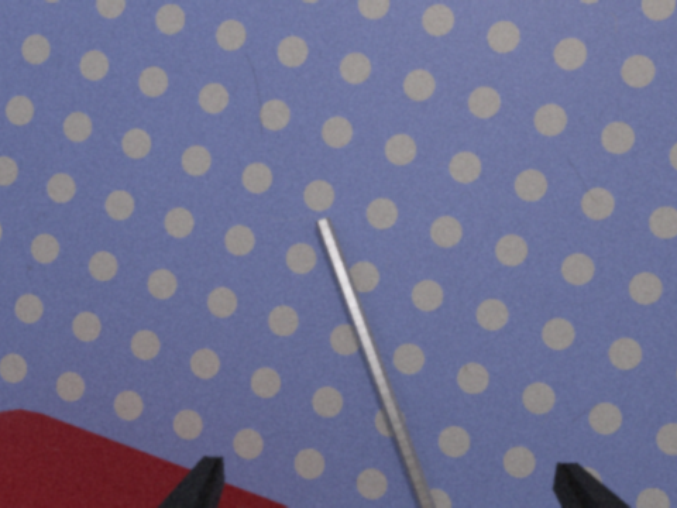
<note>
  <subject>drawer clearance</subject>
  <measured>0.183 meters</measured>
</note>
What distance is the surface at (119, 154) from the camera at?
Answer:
0.152 meters, roughly.
